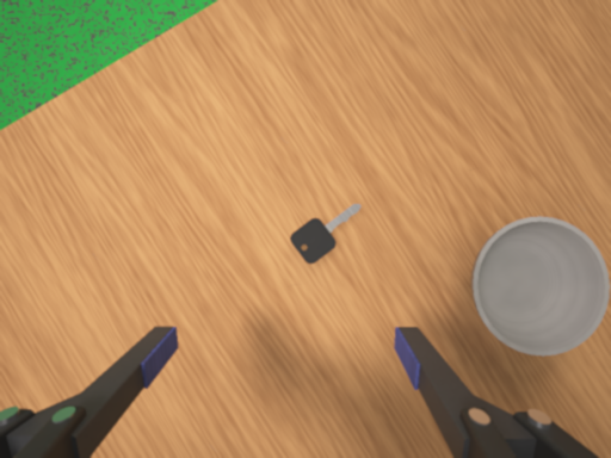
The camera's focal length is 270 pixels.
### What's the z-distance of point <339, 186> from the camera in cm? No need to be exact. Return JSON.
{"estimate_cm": 19}

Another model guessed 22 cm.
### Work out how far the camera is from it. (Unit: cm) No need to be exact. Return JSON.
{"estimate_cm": 19}

